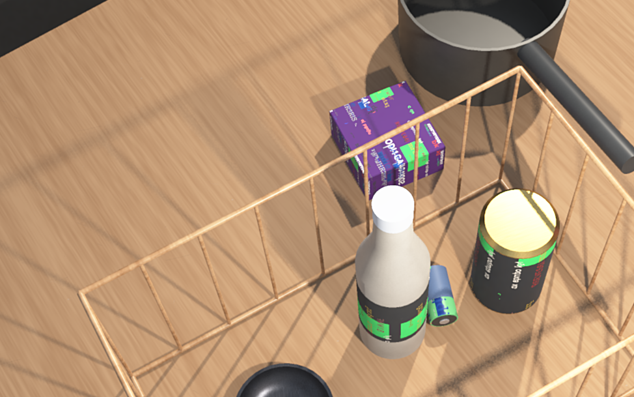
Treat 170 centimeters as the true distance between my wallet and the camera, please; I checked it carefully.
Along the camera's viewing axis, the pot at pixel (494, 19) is 111.4 centimeters out.
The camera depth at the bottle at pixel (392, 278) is 80.4 centimeters.
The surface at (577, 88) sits 94 centimeters from the camera.
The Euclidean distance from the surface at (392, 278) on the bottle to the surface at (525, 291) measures 16.2 centimeters.
